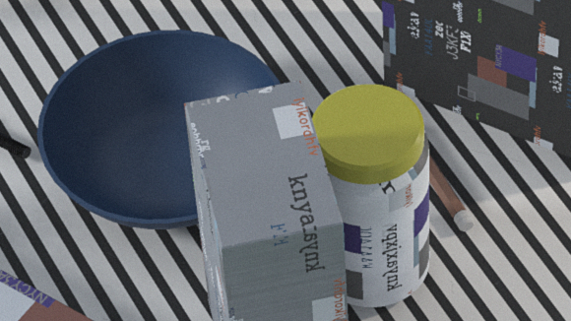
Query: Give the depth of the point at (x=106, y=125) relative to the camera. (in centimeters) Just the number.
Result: 141.3
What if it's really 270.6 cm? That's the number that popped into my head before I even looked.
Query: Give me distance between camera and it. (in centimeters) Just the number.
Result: 141.3
